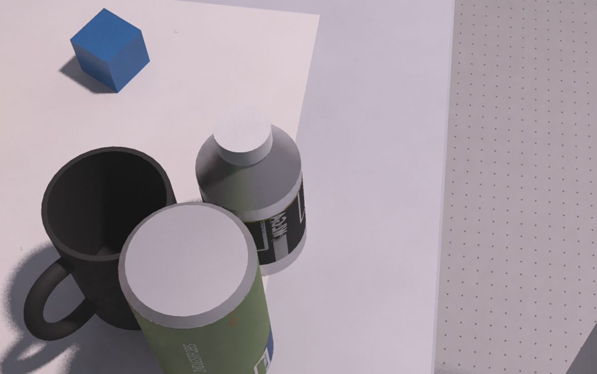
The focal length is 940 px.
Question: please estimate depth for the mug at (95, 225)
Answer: ~56 cm.

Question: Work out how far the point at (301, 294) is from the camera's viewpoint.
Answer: ~56.4 cm.

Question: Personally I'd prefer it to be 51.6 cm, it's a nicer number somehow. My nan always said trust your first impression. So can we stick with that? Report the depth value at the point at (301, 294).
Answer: ~56.4 cm.

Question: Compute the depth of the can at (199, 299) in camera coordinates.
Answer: ~43.2 cm.

